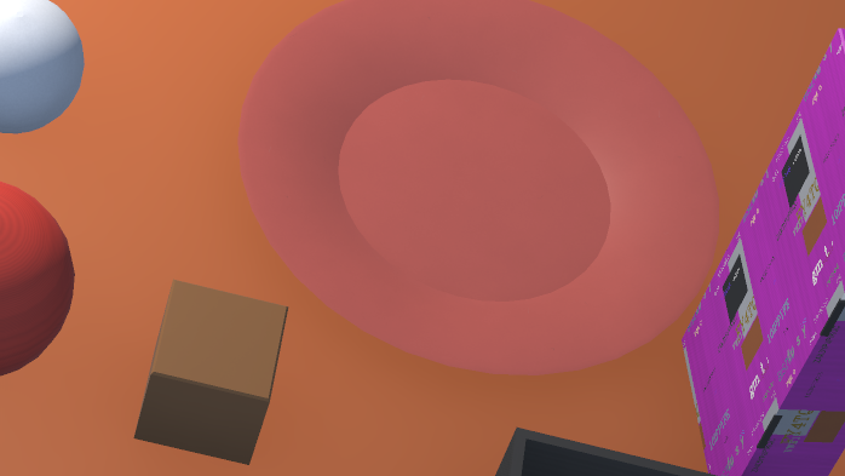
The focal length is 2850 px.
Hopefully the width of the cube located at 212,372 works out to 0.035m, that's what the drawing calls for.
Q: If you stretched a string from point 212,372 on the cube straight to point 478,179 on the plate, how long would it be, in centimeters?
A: 18.4 cm
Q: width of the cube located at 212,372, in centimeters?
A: 4.4 cm
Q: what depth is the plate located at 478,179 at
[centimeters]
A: 117.5 cm
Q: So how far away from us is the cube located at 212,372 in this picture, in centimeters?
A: 103.4 cm
